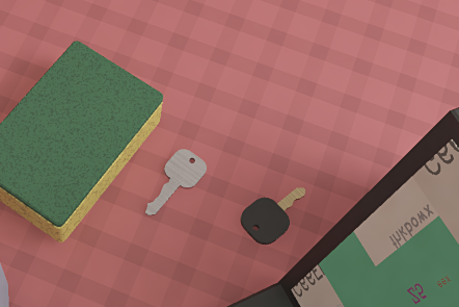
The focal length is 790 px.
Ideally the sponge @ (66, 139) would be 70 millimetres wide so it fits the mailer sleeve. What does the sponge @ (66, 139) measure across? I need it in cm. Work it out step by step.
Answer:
Distance ≈ 49.4 cm
Endpoints: (21, 99), (116, 175)
Size in pixels = √((116 − 21)² + (175 − 99)²) = 122 px
True size = distance × size in pixels / focal length = 49.4 × 122 / 790 = 7.6 cm
